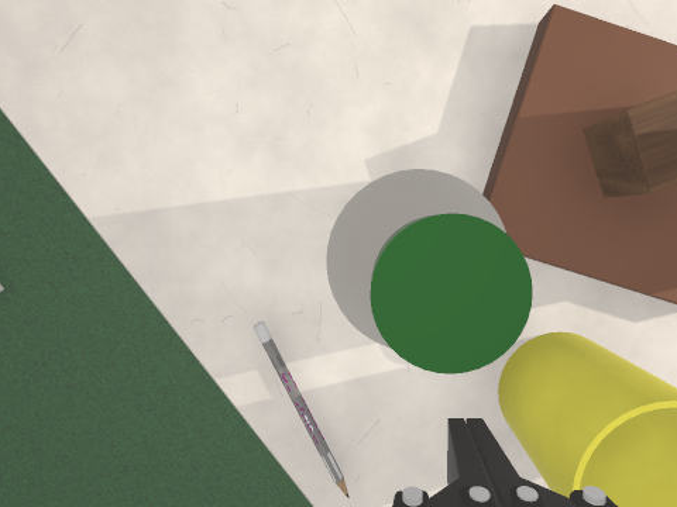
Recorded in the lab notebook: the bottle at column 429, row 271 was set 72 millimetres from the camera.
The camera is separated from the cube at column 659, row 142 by 182 millimetres.
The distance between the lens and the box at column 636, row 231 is 227 millimetres.
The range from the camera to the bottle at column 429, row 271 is 72 millimetres.
